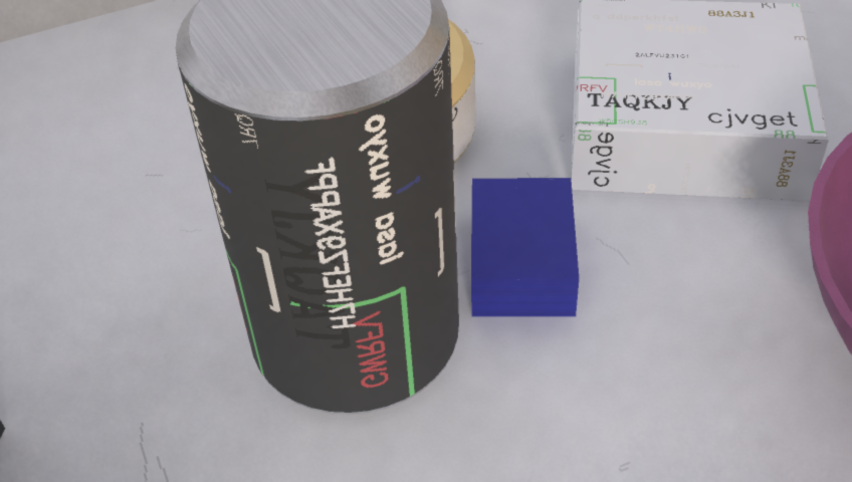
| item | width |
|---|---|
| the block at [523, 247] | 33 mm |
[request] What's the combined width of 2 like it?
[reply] 66 mm.
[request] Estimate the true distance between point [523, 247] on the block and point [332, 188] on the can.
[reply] Around 105 mm.
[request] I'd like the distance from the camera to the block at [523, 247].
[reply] Around 344 mm.
